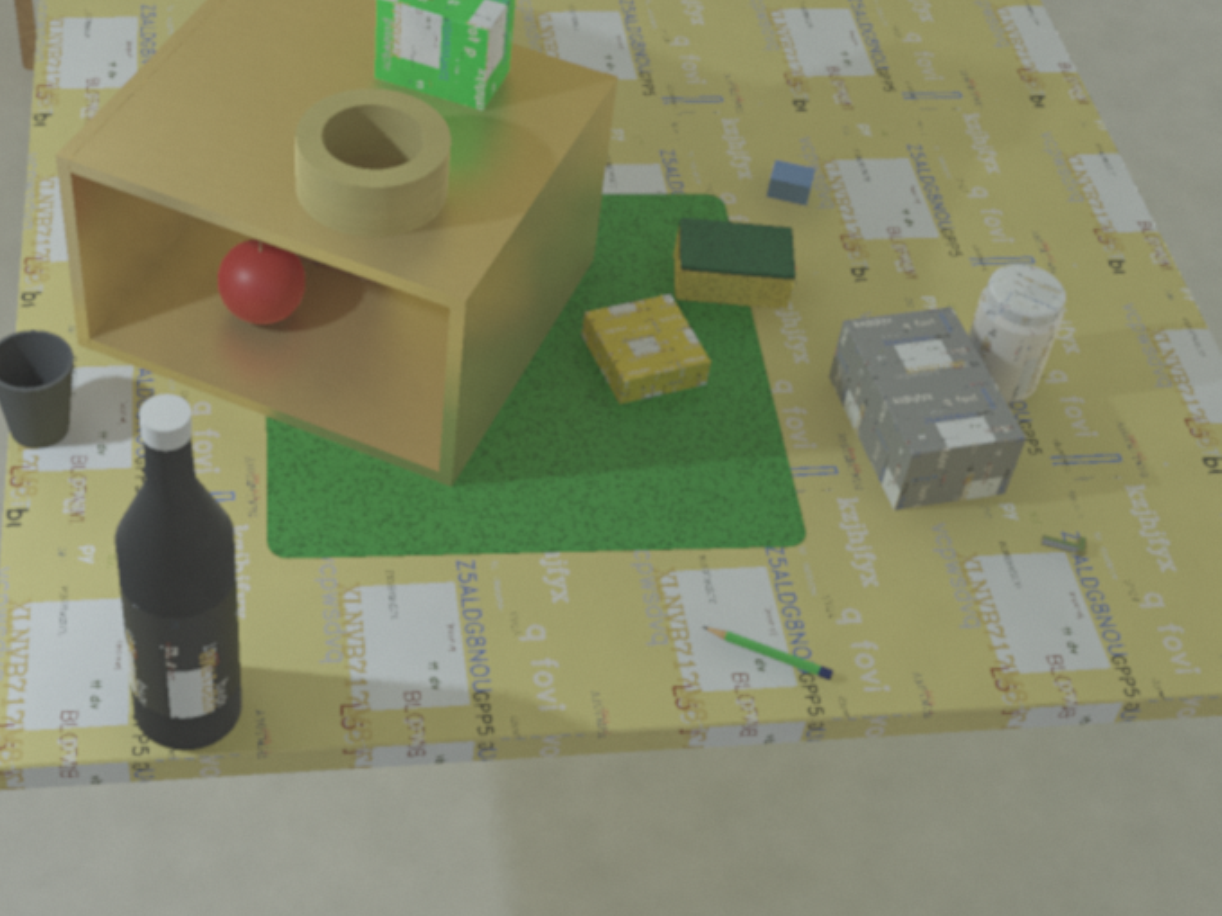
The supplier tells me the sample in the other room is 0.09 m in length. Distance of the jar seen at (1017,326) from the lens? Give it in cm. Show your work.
Real span ≈ 9.8 cm
Endpoints: (994, 380), (1036, 267)
Span in the image = √((1036 − 994)² + (380 − 267)²) = 121 px
Focal length ≈ 2000 px
Distance = focal length × real span / span in the image = 2000 × 9.8 / 121 = 162.0 cm
